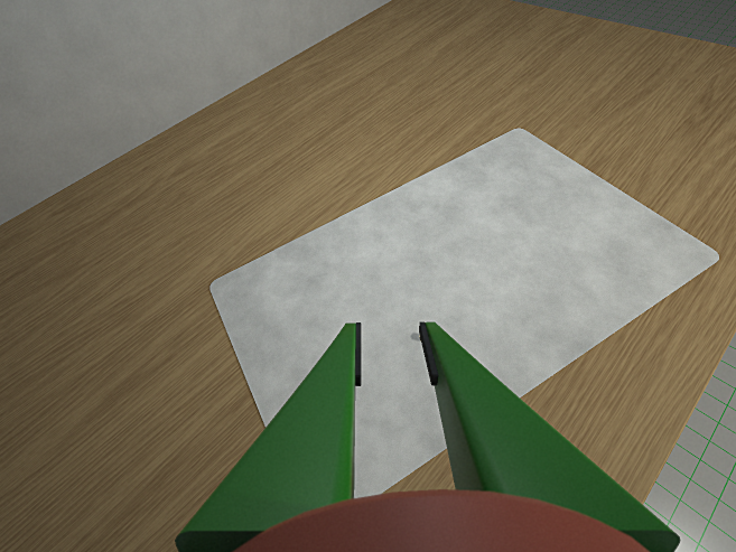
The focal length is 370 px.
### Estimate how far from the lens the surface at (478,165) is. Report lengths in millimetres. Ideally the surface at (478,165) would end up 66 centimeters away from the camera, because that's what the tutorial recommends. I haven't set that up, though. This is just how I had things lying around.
The camera is 621 mm from the surface at (478,165).

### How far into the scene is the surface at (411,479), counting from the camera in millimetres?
Approximately 375 mm.

